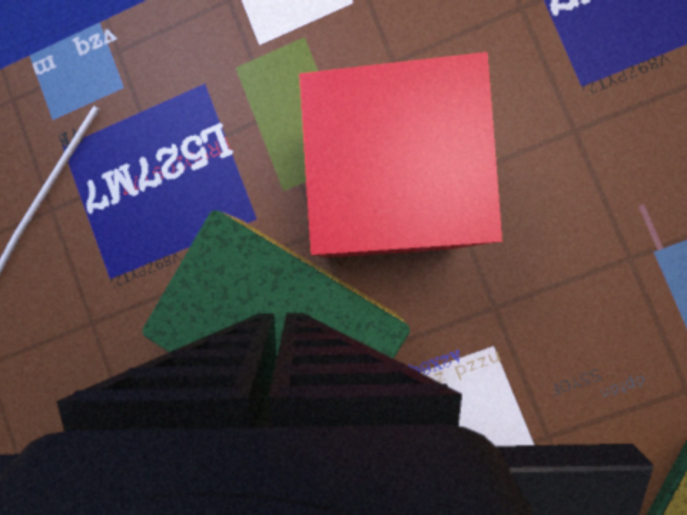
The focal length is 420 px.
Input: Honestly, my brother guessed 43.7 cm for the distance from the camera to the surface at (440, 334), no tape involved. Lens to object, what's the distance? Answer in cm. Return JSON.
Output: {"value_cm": 19.3}
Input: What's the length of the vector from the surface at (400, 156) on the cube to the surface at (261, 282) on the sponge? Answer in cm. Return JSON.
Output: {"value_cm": 6.9}
